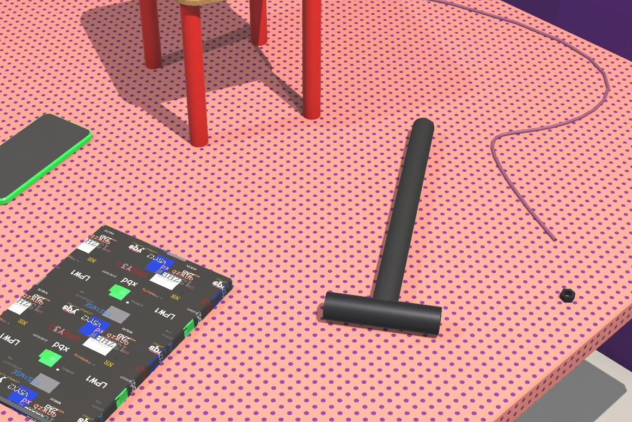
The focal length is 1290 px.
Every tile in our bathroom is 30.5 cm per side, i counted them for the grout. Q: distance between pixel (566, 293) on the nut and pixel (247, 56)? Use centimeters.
53.7 cm.

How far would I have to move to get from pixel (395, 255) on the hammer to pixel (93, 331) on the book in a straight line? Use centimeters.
30 cm.

